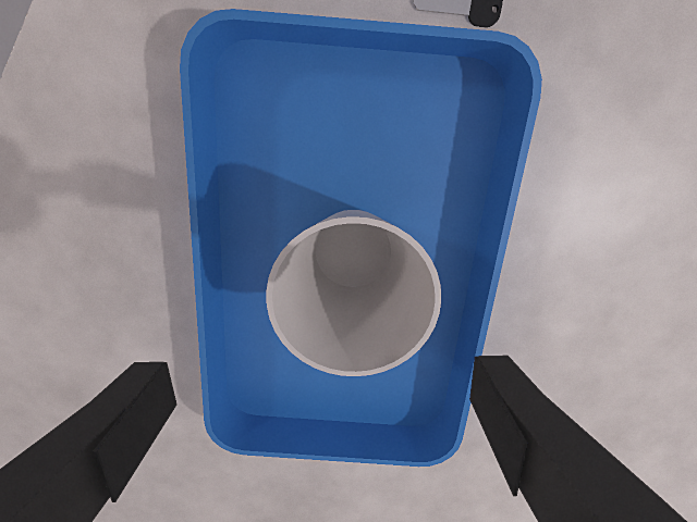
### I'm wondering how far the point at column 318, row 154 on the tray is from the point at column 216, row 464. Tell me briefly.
Just about 11.7 in.

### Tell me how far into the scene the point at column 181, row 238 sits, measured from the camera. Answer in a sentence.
Its depth is about 10.3 in.

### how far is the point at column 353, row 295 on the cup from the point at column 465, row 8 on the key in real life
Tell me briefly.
Looks like 7.6 in.

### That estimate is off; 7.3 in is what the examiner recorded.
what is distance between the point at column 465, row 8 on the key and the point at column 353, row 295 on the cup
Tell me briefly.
Based on your figure, 7.3 in.

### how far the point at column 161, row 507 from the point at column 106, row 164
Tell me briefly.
Straight line: 12.4 in.

